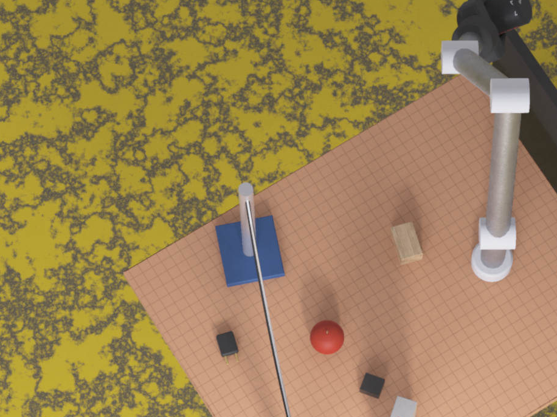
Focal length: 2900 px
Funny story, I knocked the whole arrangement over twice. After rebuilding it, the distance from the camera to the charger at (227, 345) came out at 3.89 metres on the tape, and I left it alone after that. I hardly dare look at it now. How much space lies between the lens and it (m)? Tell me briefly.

That's 3.89 metres.

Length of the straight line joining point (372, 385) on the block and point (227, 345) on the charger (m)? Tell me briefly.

I get 0.2 metres.

